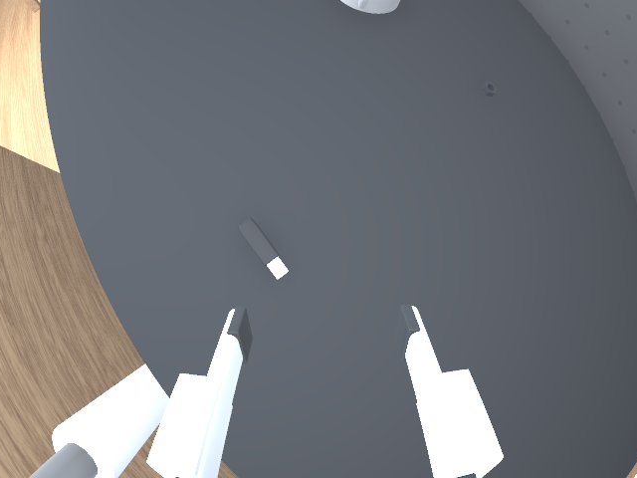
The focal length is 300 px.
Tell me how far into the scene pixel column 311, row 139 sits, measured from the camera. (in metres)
0.259 m
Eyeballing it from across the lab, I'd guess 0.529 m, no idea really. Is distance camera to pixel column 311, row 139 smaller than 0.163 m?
no
